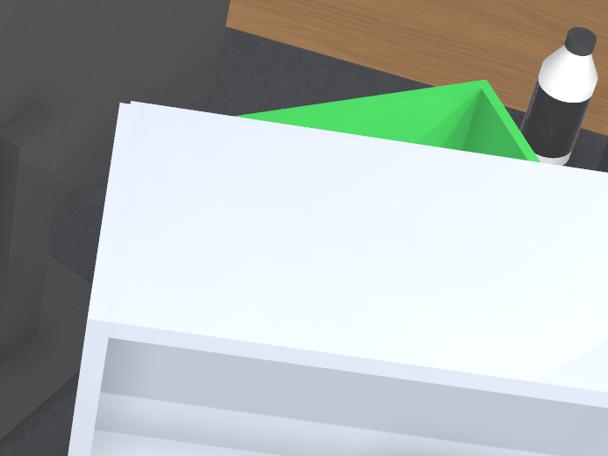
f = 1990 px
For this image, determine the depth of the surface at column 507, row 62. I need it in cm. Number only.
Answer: 343.9
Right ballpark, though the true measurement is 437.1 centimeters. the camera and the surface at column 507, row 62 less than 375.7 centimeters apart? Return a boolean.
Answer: False
